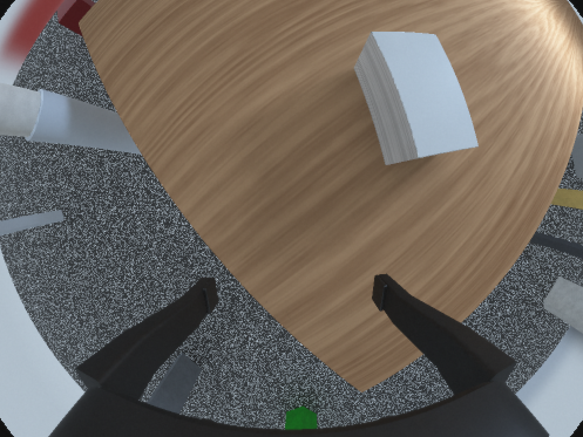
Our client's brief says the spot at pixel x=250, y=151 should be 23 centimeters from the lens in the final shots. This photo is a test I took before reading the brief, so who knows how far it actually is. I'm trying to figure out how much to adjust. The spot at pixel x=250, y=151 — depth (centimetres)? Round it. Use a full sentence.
The camera sees the spot at pixel x=250, y=151 at a depth of 17 centimeters.

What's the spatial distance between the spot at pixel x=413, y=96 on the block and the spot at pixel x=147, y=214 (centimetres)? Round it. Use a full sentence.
The straight-line distance between the spot at pixel x=413, y=96 on the block and the spot at pixel x=147, y=214 is 126 centimeters.

